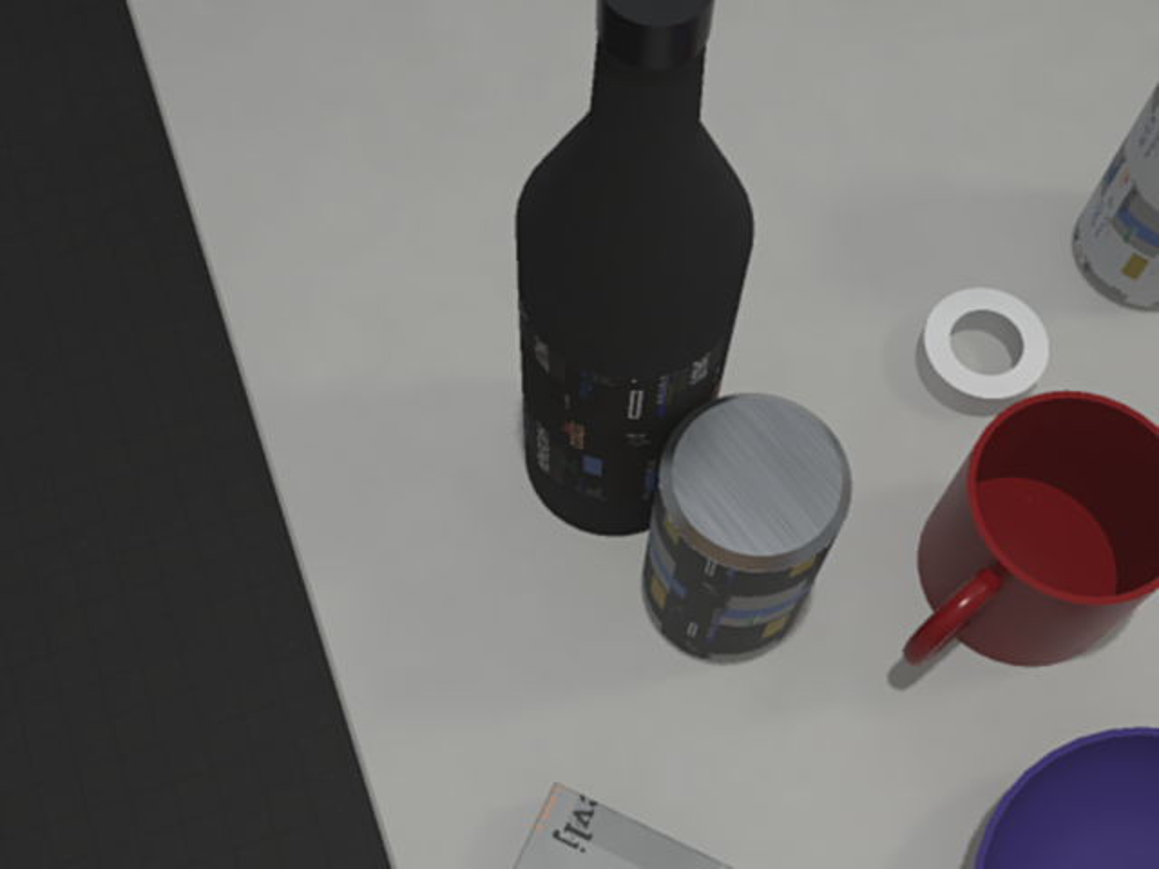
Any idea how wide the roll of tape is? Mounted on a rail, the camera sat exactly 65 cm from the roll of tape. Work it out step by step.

Depth: about 65.0 cm (given)
Edge pixels: (925, 324), (1037, 380)
Apparent size = sqrt((1037 - 925)^2 + (380 - 324)^2) = 125 px
Focal length: about 1530 px
True size = depth * apparent size / focal length = 65.0 * 125 / 1530 = 5.3 cm
